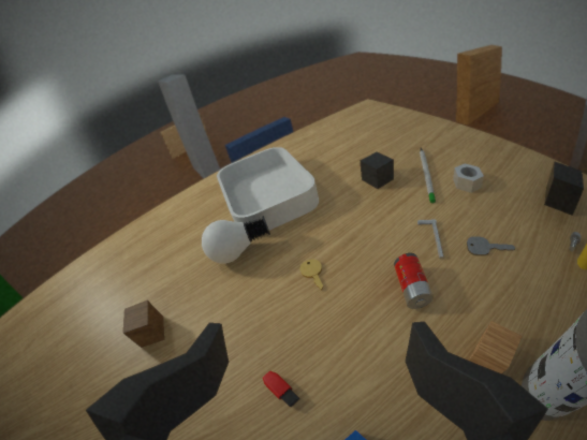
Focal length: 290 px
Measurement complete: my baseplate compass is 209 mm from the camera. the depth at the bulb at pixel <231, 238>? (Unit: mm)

around 322 mm

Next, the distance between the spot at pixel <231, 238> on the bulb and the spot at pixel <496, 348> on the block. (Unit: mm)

around 282 mm

